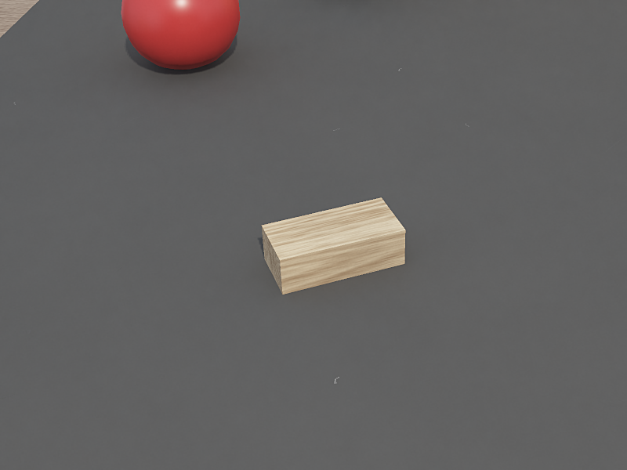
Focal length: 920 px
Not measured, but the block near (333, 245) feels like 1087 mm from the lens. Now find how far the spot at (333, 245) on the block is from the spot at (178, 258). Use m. Looks like 0.067 m.
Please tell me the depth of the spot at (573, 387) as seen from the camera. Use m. The camera is 0.305 m from the spot at (573, 387).
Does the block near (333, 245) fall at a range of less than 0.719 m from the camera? yes
